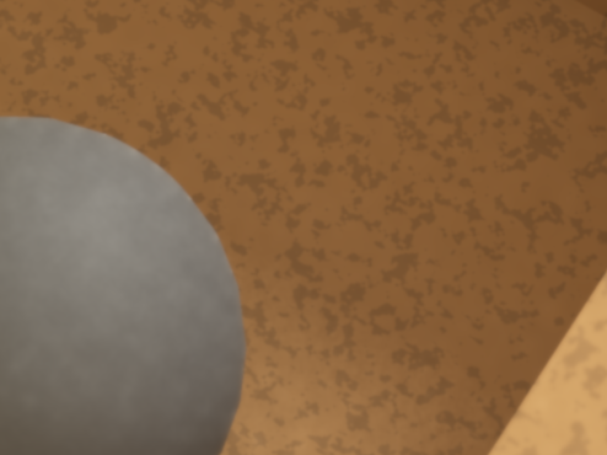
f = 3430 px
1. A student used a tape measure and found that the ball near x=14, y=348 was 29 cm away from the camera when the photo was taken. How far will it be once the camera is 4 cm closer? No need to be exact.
That would be 25 cm.
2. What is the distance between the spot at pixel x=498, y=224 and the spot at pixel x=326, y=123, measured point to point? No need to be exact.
Straight line: 2 cm.
